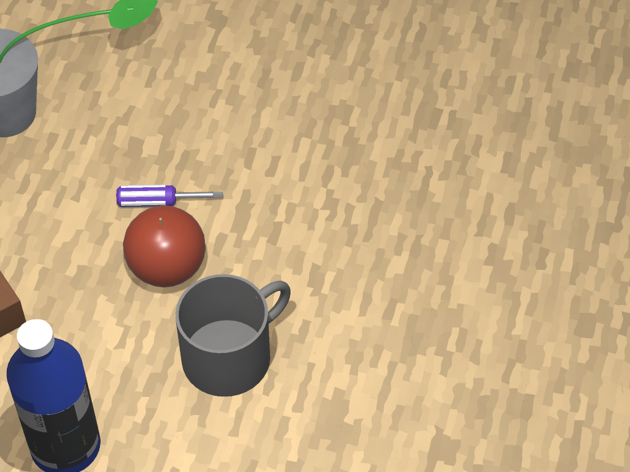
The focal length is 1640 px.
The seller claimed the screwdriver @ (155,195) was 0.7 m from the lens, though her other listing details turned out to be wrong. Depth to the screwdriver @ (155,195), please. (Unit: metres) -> 1.7
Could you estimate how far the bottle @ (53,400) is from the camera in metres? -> 1.4
